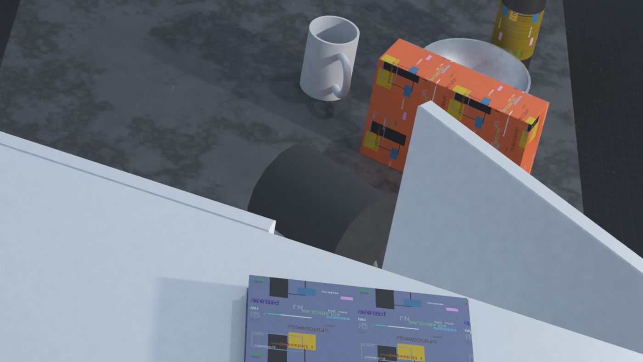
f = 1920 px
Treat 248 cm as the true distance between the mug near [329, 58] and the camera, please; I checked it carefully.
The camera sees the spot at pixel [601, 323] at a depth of 139 cm.
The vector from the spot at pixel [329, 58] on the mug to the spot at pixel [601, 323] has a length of 114 cm.
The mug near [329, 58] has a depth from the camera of 248 cm.
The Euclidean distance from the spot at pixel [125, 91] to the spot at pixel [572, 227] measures 119 cm.
